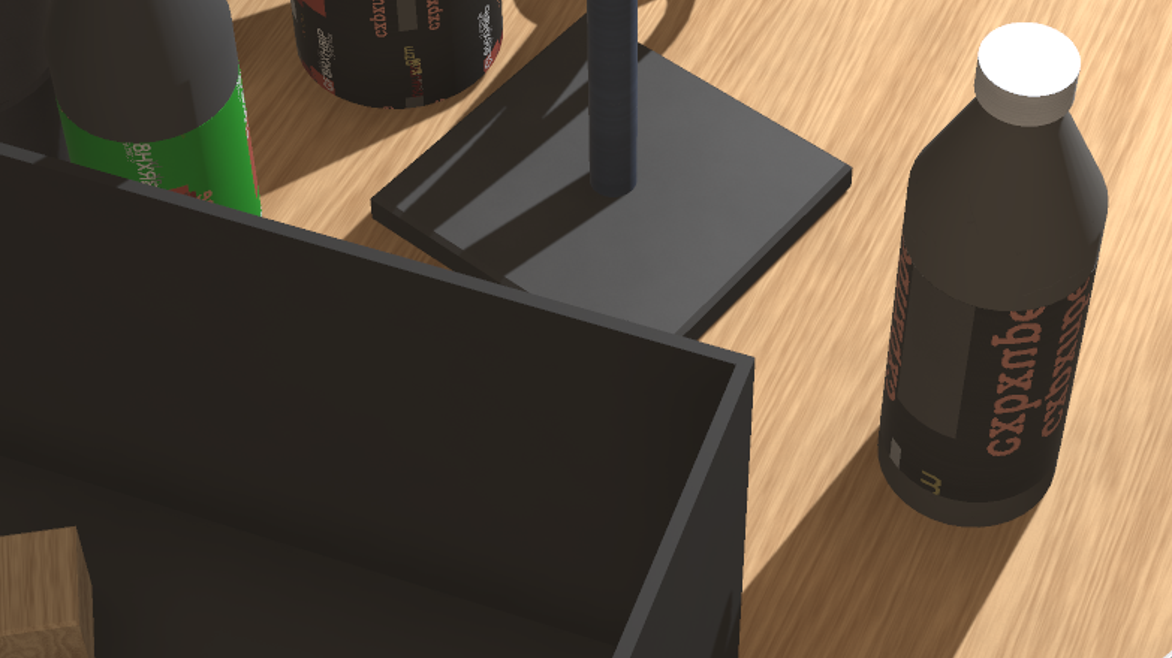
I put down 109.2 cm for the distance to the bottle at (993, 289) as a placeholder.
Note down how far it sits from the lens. Approx. 82.6 cm.
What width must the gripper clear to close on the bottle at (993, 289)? Approx. 6.1 cm.
